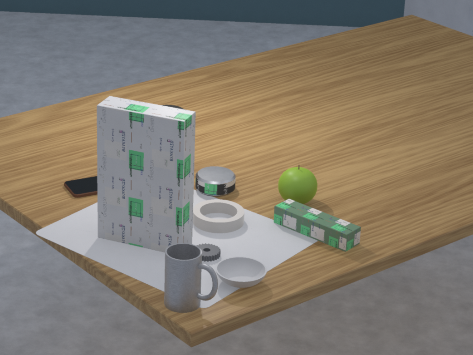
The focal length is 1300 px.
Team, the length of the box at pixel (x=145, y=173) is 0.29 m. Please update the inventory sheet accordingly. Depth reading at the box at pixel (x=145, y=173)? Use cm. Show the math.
True size ≈ 29.0 cm (from the question)
Endpoints: (142, 247), (146, 102)
Size in pixels = √((146 - 142)² + (247 - 102)²) = 145 px
Distance from the camera = focal length × true size / size in pixels = 1300 × 29.0 / 145 = 260.0 cm
